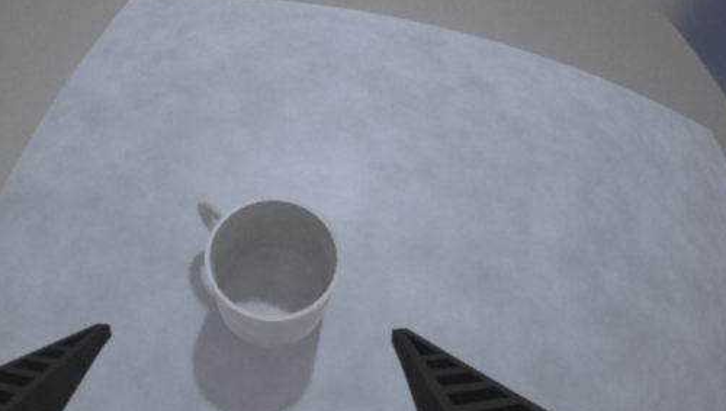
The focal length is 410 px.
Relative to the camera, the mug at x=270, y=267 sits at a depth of 32.4 centimeters.
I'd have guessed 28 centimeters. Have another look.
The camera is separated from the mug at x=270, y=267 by 32.4 centimeters.
